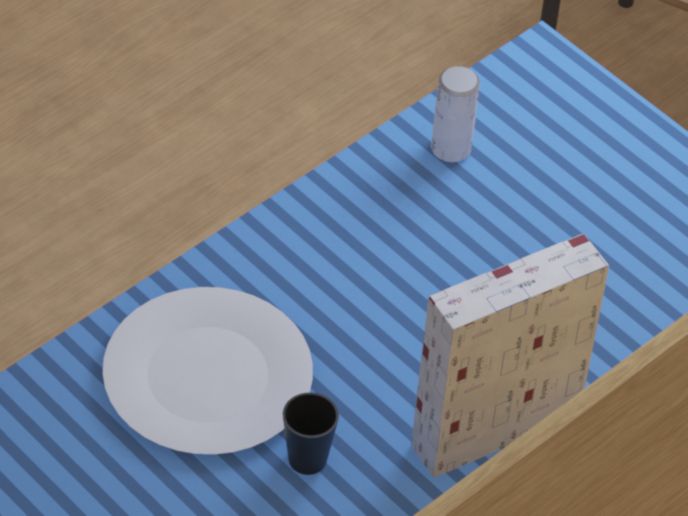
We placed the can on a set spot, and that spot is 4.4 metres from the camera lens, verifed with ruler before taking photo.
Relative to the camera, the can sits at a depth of 4.4 metres.
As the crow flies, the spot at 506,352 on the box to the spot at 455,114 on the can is 0.62 metres.
